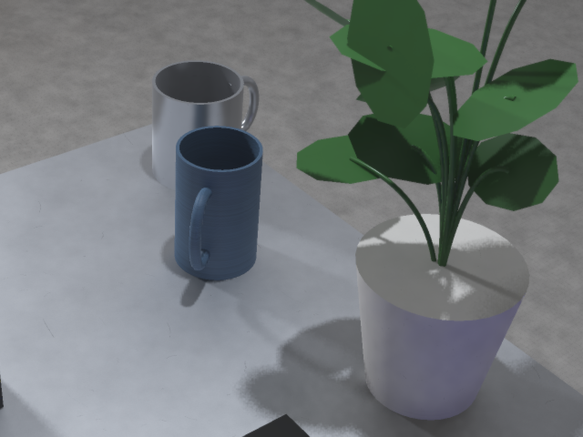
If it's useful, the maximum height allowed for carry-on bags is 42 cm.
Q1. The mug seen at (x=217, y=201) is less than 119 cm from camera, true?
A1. yep

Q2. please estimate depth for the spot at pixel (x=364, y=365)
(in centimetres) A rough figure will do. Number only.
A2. 91

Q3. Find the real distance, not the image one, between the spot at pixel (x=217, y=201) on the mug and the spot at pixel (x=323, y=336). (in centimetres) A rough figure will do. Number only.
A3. 15

